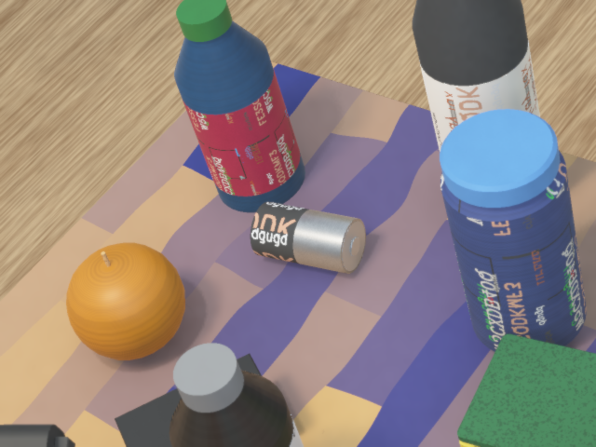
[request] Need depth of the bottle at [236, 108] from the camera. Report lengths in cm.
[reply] About 86.2 cm
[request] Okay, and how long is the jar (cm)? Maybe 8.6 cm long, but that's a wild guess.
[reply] About 12.5 cm
